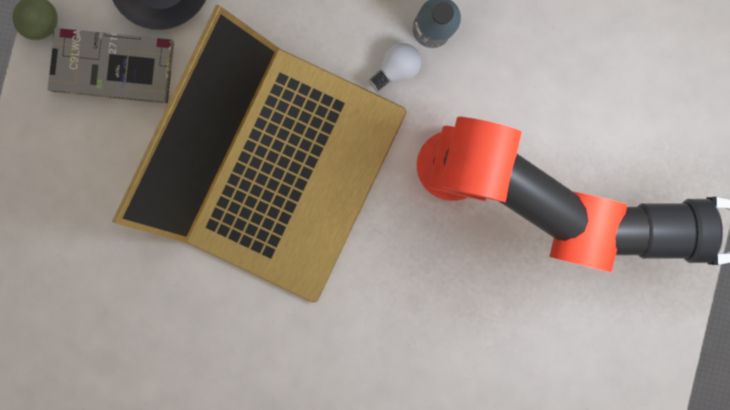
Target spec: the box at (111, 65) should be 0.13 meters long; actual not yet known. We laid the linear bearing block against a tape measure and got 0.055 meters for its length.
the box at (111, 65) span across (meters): 0.09
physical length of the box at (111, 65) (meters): 0.18
